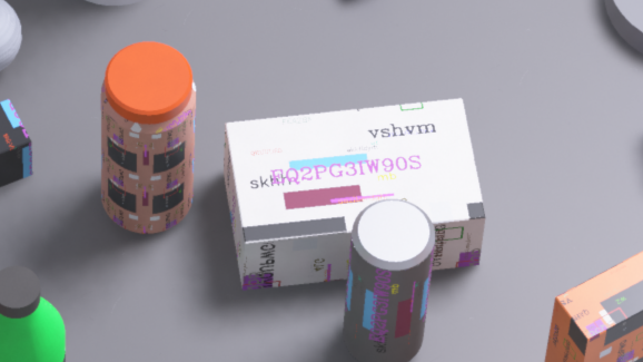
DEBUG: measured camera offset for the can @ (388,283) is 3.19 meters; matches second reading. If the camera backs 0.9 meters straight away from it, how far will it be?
4.09 meters
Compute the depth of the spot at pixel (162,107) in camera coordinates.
3.21 meters
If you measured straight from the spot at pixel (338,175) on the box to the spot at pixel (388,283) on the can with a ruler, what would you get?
0.14 meters
